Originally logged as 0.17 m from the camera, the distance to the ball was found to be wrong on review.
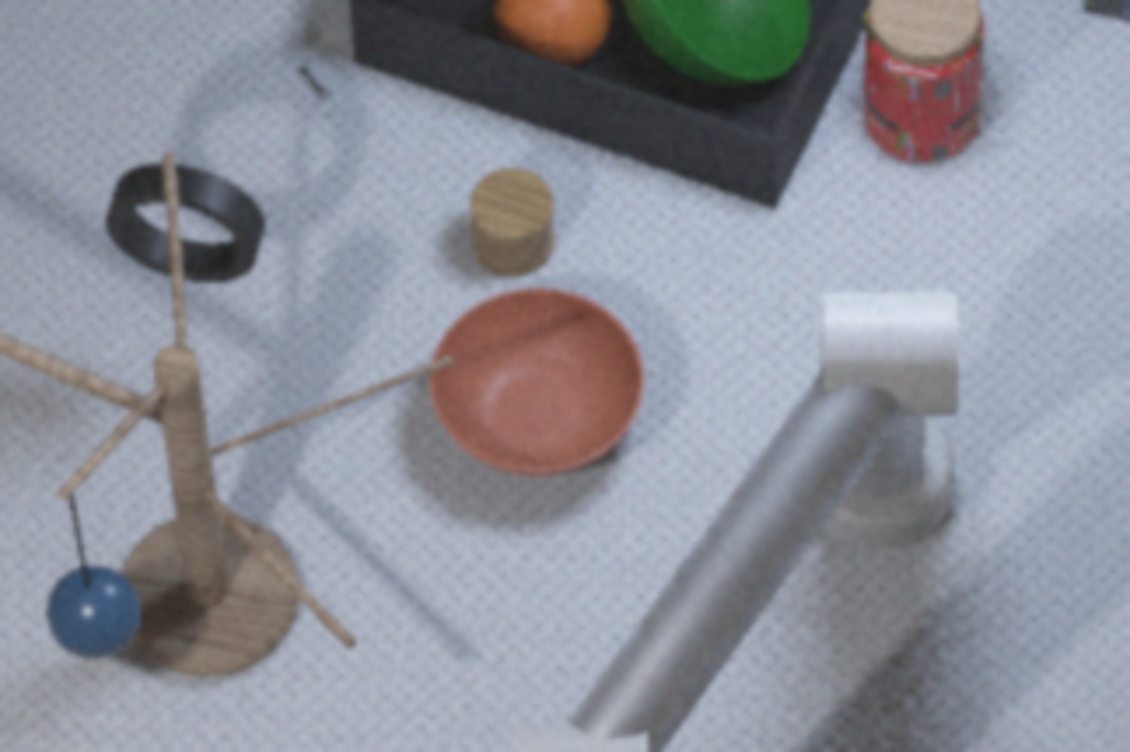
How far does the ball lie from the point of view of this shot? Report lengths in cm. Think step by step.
Actual size ≈ 5.4 cm
Endpoints: (60, 579), (124, 644)
Size in pixels = √((124 − 60)² + (644 − 579)²) = 91 px
Focal length ≈ 6090 px
Distance = focal length × actual size ÷ size in pixels = 6090 × 5.4 ÷ 91 = 361.4 cm
